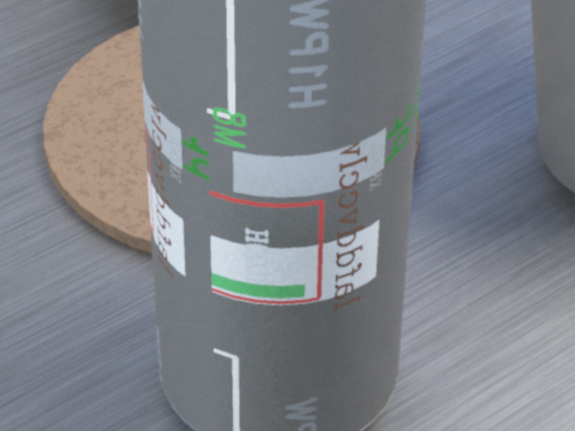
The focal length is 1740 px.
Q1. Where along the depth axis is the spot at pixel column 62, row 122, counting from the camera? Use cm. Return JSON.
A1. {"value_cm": 44.7}

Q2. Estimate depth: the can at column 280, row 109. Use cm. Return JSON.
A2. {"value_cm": 30.3}

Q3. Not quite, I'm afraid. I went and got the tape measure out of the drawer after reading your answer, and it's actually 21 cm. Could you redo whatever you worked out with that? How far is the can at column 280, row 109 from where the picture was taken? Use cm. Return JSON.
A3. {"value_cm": 21}

